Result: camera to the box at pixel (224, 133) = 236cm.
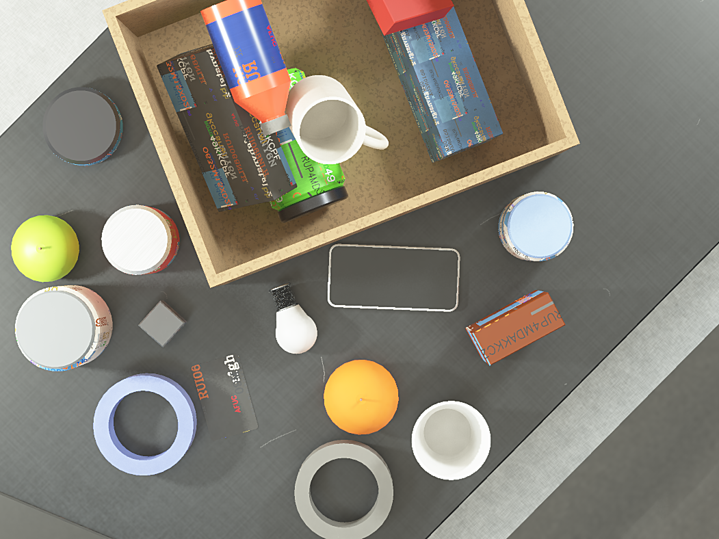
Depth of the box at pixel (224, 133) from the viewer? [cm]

236

